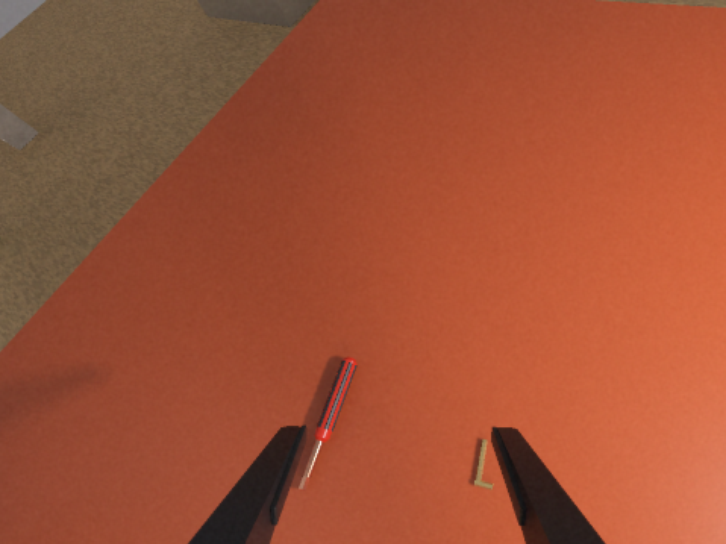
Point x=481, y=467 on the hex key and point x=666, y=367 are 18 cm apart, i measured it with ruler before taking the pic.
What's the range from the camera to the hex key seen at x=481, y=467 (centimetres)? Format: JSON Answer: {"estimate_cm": 35}
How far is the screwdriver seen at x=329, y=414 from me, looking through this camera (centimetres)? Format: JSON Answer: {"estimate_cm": 42}
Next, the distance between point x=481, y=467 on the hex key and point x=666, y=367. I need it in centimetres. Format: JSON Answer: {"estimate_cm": 18}
